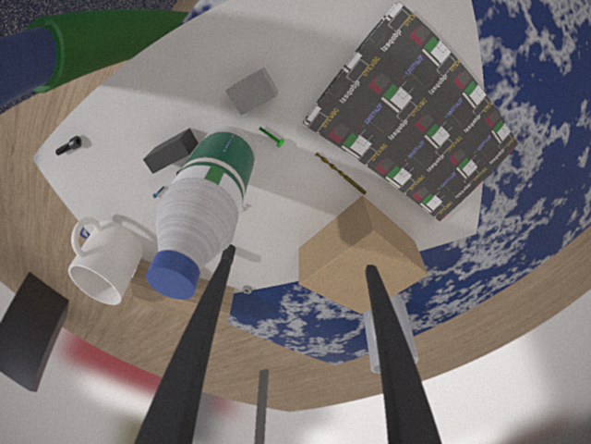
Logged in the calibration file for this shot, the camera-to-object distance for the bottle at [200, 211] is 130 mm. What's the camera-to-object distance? 130 mm
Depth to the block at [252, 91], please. 171 mm
